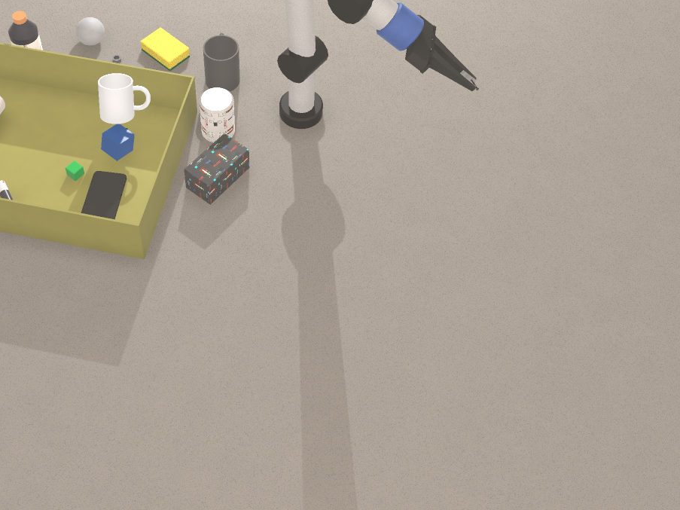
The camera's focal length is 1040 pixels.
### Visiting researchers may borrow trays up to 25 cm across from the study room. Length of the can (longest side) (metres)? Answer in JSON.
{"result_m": 0.11}

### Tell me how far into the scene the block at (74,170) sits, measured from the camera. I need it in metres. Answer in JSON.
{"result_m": 2.2}

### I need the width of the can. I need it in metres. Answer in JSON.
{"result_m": 0.07}

